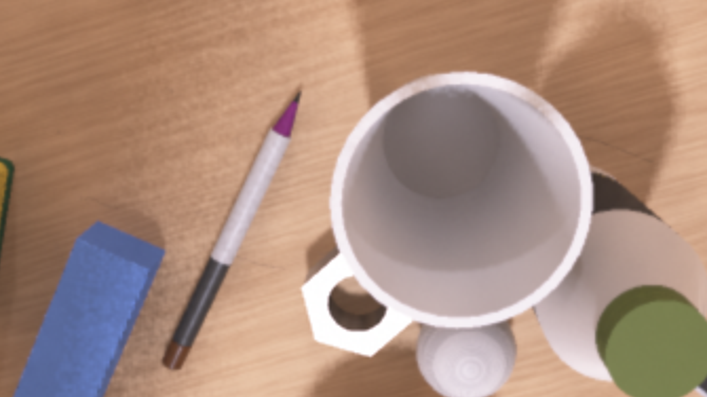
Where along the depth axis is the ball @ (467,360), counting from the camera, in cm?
Around 33.4 centimetres.
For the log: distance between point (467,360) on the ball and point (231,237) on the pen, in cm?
Around 10.4 centimetres.
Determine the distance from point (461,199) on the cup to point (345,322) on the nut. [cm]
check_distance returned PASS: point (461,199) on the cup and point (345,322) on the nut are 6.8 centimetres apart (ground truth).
6.8 centimetres.
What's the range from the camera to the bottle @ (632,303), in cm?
Around 23.9 centimetres.
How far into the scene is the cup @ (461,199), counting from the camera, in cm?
Around 35.2 centimetres.
